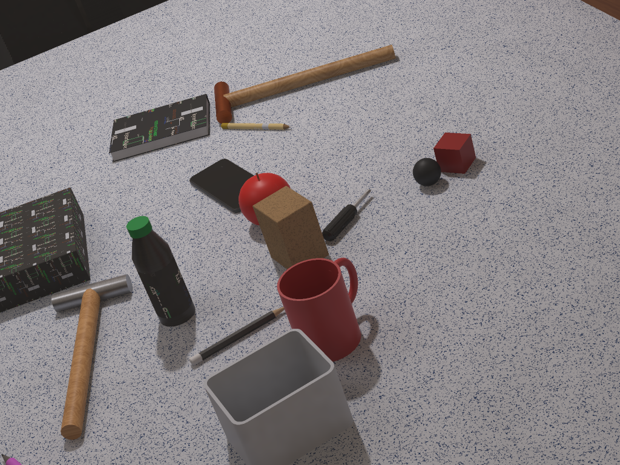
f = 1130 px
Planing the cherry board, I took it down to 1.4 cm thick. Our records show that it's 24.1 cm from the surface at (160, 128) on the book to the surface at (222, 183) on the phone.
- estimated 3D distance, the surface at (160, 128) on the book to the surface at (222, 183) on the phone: 24.1 cm
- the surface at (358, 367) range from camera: 133.1 cm
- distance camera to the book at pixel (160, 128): 192.5 cm
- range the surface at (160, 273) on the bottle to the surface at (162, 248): 3.3 cm
